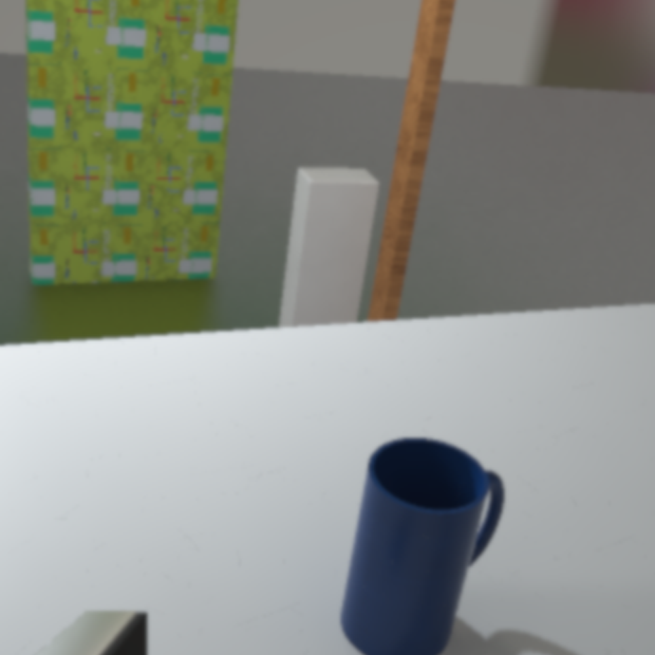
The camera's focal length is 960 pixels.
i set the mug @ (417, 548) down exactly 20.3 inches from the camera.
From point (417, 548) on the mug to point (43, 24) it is 84.5 inches.
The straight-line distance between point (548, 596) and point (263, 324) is 81.3 inches.
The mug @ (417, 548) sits 20.3 inches from the camera.
